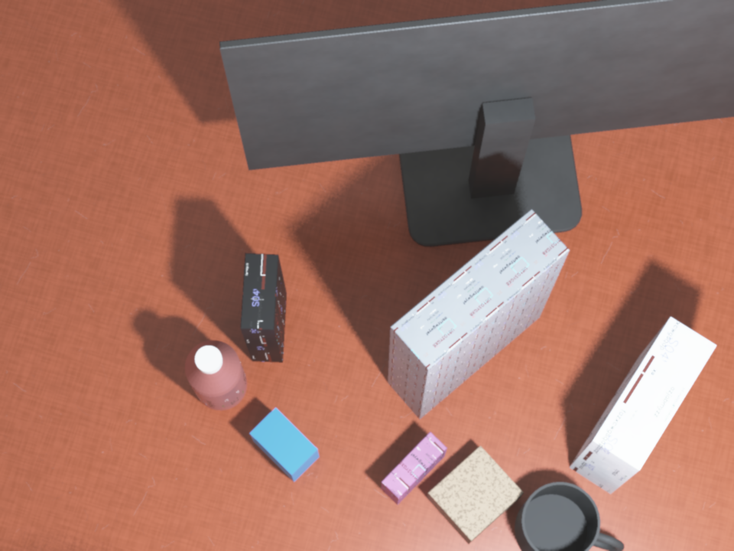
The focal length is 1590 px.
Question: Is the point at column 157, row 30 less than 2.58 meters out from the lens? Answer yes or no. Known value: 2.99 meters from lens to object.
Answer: no

